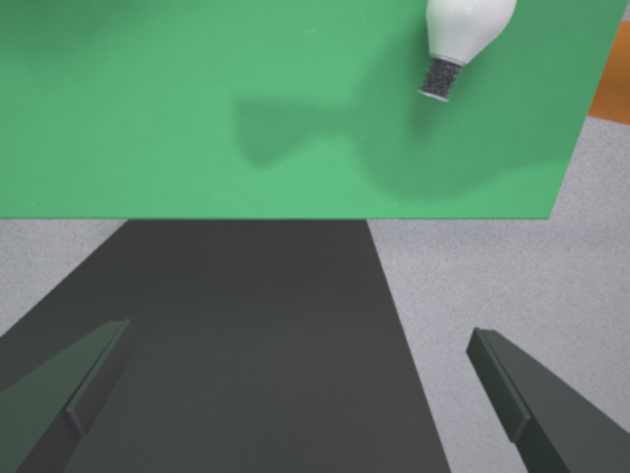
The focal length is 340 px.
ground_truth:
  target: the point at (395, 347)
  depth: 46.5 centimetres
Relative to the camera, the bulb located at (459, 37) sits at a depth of 11.7 centimetres.
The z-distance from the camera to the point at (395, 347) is 46.5 centimetres.
